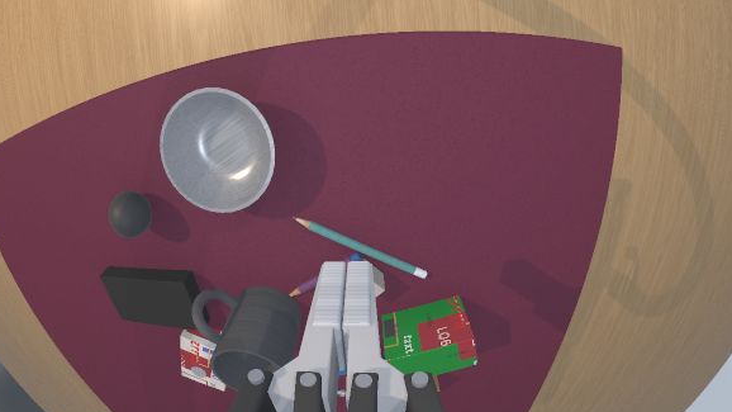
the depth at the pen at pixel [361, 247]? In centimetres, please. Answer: Roughly 27.7 cm.
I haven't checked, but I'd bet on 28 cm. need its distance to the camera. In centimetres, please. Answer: Roughly 27.7 cm.
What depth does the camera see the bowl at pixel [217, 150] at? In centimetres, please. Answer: Roughly 24.2 cm.
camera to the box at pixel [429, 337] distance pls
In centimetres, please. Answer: Roughly 27.3 cm.
